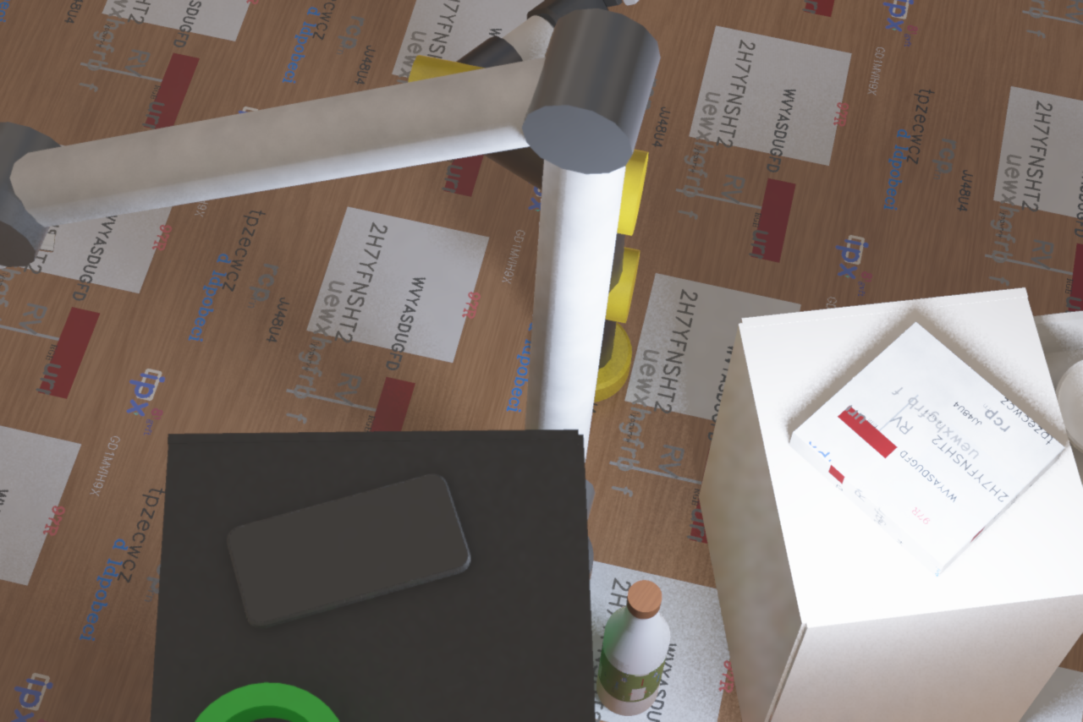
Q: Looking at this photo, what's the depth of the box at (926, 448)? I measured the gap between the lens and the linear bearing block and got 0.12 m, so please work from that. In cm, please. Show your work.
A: Actual size ~ 16.5 cm
Opposite edges: (852, 380), (1002, 513)
Apparent size = sqrt((1002 - 852)**2 + (513 - 380)**2) = 200 px
Focal length ~ 2070 px
Distance = focal length * actual size / apparent size = 2070 * 16.5 / 200 = 170.8 cm
